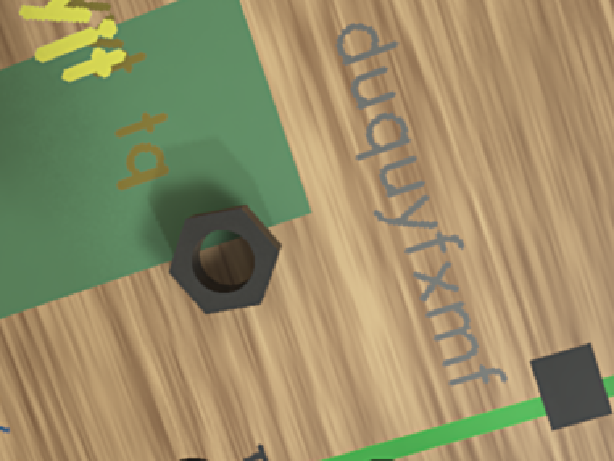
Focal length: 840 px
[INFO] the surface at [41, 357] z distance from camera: 0.234 meters
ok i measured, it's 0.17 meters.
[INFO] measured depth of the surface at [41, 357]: 0.17 meters
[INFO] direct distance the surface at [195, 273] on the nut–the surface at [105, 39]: 0.049 meters
